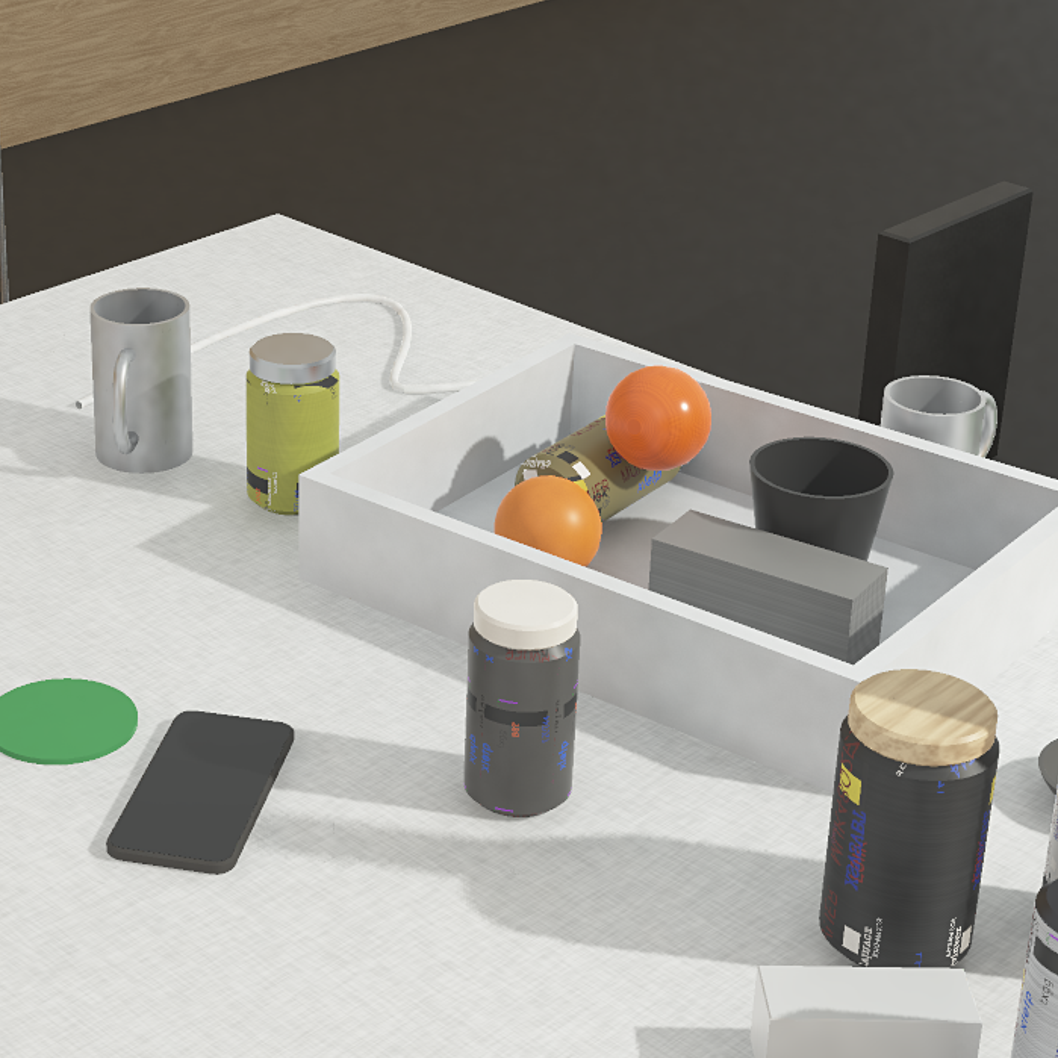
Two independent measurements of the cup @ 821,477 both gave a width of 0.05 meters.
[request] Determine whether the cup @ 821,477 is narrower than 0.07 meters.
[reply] yes
